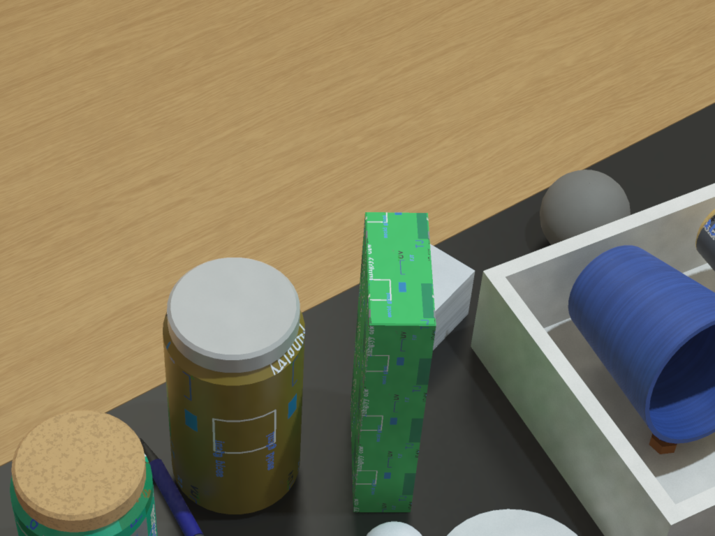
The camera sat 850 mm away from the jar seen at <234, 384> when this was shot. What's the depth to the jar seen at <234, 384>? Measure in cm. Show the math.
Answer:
Depth = 85.0 cm (given)
There's nothing to calculate: the depth is 85.0 cm.
